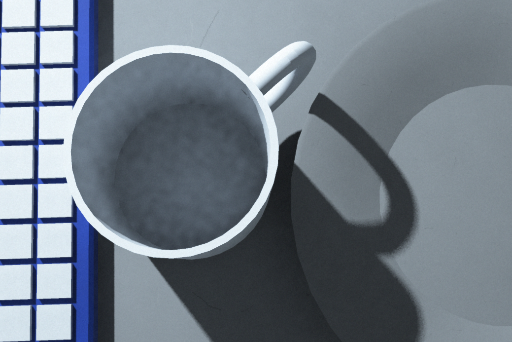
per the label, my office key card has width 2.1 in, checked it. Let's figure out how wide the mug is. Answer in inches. 3.1
